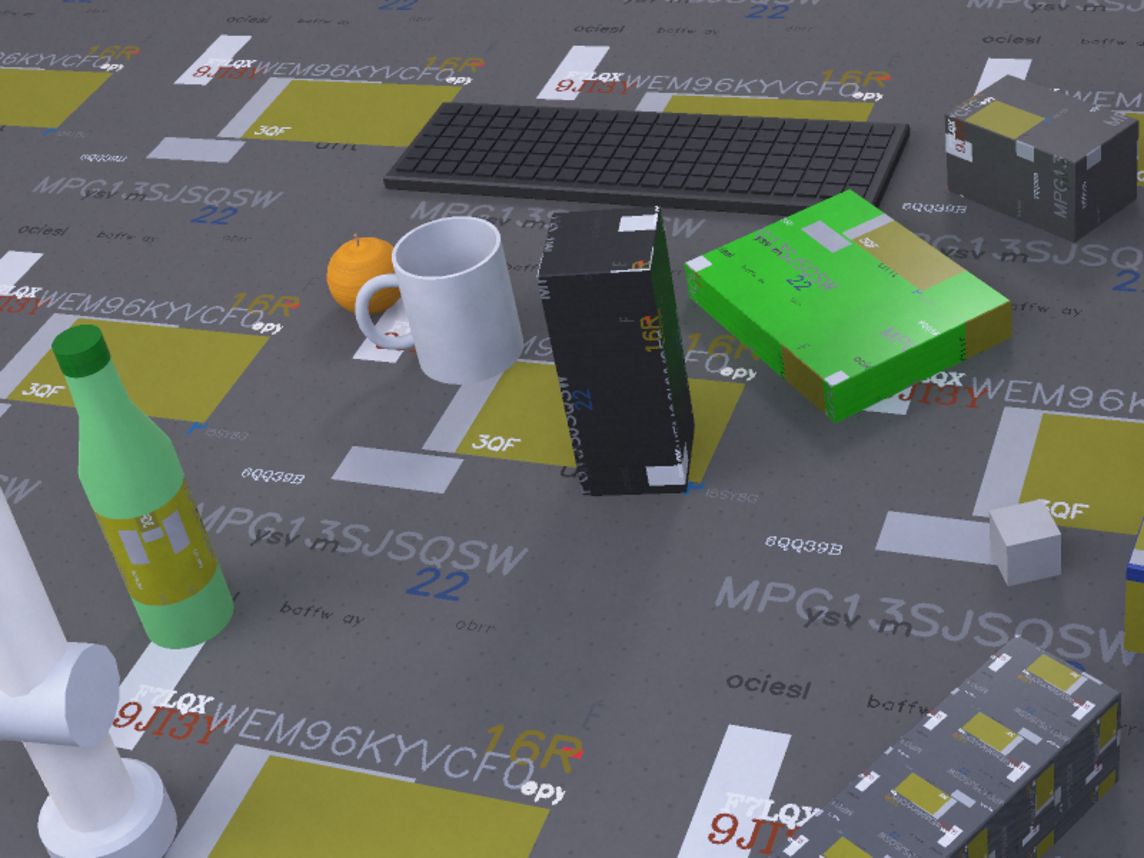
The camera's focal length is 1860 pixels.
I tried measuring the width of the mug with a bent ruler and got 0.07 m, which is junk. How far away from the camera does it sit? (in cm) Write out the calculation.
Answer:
True span ≈ 11.8 cm
Edges: (357, 323), (511, 288)
Span in the image = √((511 − 357)² + (323 − 288)²) = 158 px
Distance = focal length × true span / span in the image = 1860 × 11.8 / 158 = 138.9 cm
